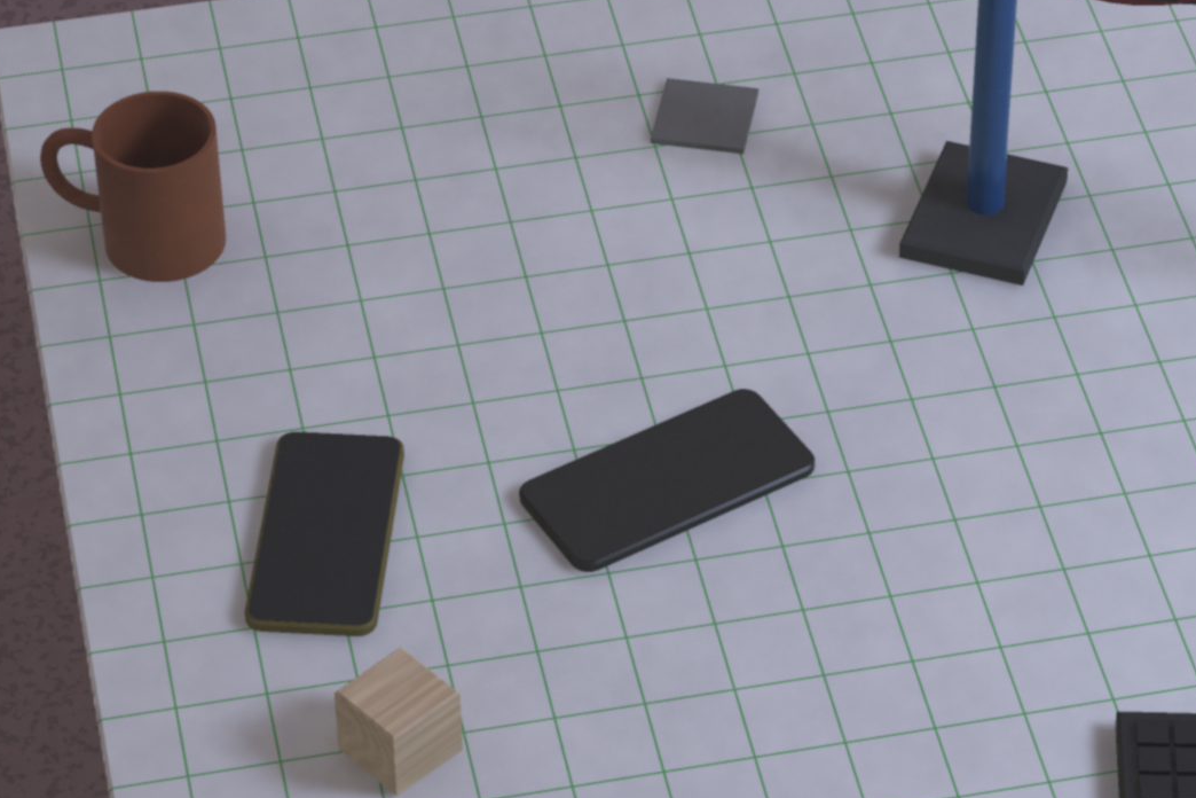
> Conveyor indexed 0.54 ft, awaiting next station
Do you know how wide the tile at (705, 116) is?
0.2 ft.
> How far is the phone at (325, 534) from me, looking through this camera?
8 ft.
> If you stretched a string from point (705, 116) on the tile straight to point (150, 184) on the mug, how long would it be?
1.1 ft.
